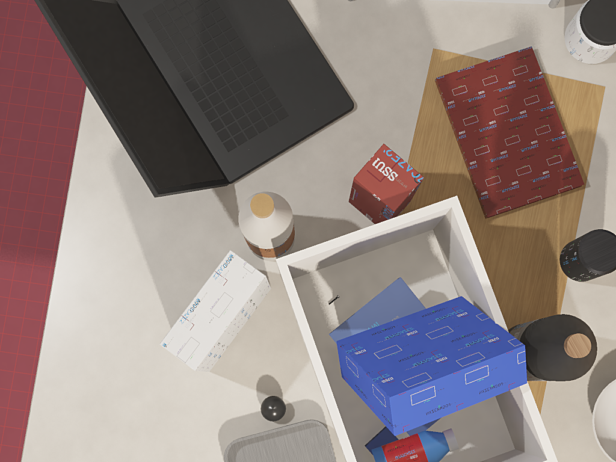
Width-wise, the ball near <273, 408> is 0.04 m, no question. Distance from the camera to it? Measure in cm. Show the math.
Actual span = 4.0 cm (given)
Opposite edges: (260, 408), (285, 408)
Span in the image = 285 - 260 = 25 px
Focal length ≈ 1040 px
Distance = focal length × actual span / span in the image = 1040 × 4.0 / 25 = 166.4 cm
